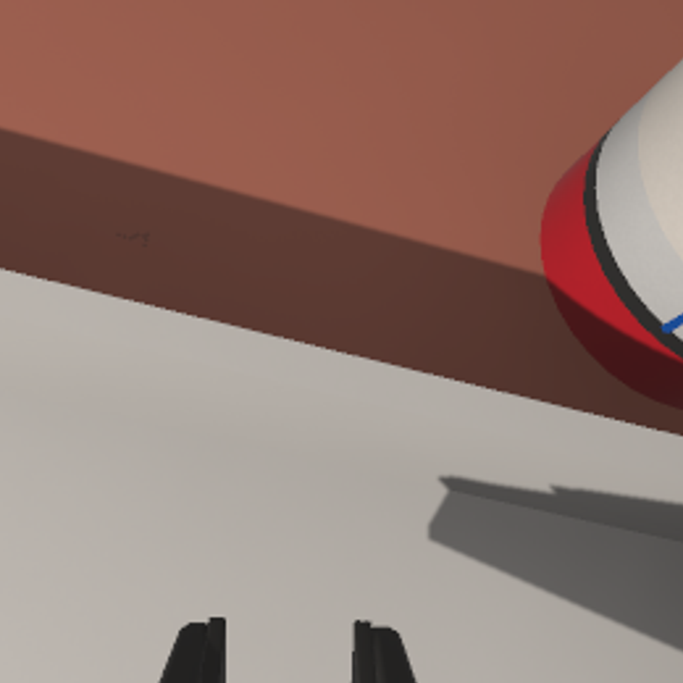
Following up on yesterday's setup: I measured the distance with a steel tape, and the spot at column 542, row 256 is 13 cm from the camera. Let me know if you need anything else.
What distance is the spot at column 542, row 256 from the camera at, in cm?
13 cm
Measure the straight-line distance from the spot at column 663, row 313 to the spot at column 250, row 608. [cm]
5.5 cm
